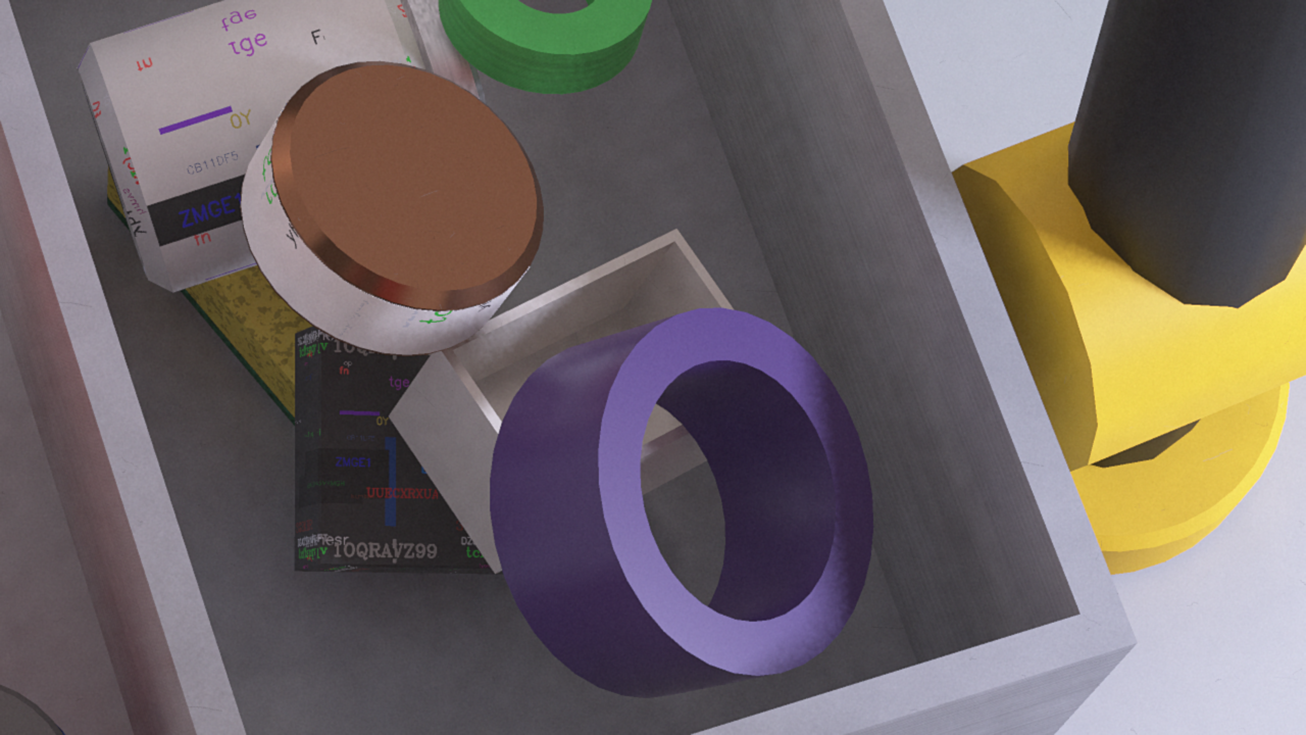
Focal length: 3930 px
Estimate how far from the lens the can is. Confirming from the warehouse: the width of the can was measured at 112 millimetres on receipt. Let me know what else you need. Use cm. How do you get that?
True size ~ 11.2 cm, as given
Edge pixels: (275, 120), (505, 296)
Apparent size = sqrt((505 - 275)**2 + (296 - 120)**2) = 290 px
Depth = focal length * true size / apparent size = 3930 * 11.2 / 290 = 151.8 cm
